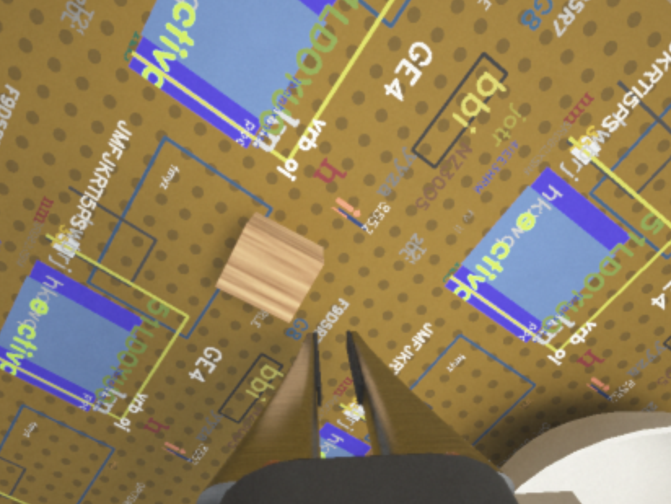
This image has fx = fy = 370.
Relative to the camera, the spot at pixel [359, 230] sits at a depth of 171mm.
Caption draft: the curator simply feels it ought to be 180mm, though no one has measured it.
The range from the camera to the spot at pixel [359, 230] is 171mm.
